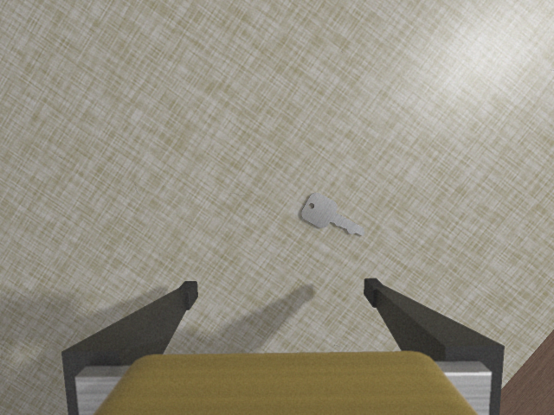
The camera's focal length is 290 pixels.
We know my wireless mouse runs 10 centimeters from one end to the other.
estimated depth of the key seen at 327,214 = 21 centimeters
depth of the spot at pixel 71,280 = 21 centimeters
